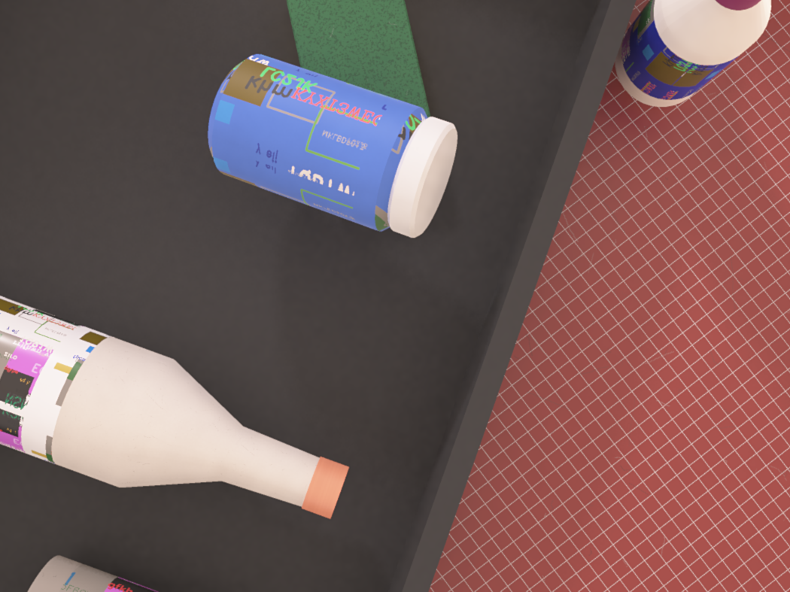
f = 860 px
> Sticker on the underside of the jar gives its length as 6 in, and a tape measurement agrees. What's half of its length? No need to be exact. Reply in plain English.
Going by the figure you gave, it's 3 in.
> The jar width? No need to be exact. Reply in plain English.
3 in
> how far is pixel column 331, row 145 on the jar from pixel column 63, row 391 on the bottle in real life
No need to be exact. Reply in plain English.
I get 9 in.
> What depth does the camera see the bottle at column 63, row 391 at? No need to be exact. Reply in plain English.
The depth is 21 in.
